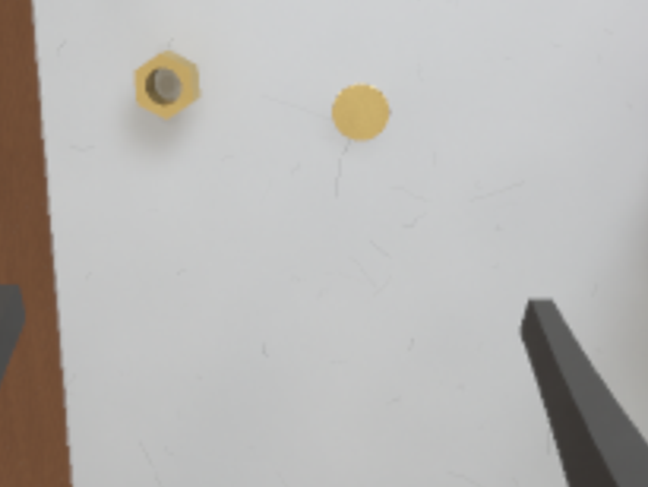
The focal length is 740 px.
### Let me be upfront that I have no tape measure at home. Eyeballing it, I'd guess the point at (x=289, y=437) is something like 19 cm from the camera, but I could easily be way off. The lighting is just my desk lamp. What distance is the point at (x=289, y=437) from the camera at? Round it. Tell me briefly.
Relative to the camera, the point at (x=289, y=437) sits at a depth of 38 cm.

